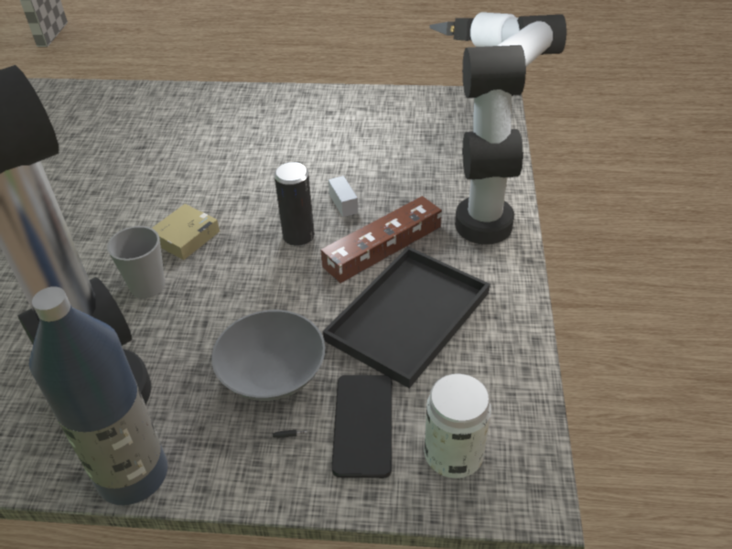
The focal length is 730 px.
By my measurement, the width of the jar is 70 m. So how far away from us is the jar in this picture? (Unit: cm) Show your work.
70 m can't be right, so I'll go by the picture.
True span ~ 7.0 cm
Edge pixels: (425, 424), (487, 427)
Span in pixels = sqrt((487 - 425)**2 + (427 - 424)**2) = 62 px
Distance = focal length * true span / span in pixels = 730 * 7.0 / 62 = 82.4 cm
